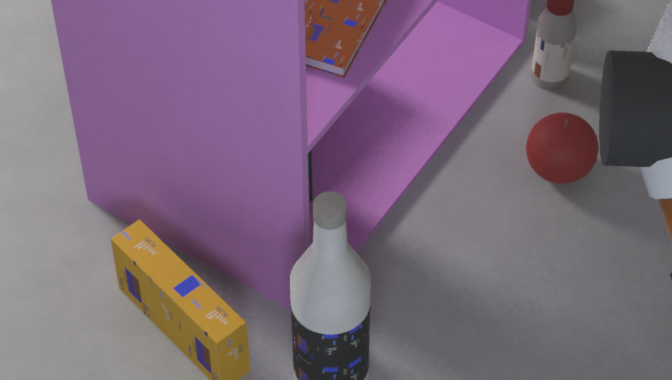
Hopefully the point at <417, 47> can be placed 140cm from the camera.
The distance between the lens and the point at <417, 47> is 207cm.
